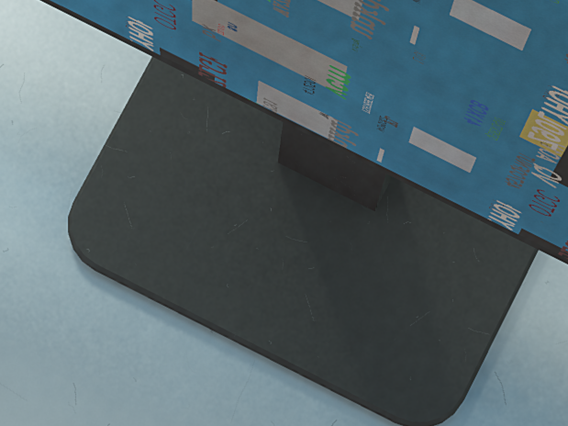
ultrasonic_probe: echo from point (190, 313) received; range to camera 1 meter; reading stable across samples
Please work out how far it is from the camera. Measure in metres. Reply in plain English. Point (190, 313) has a depth from the camera of 1 meter.
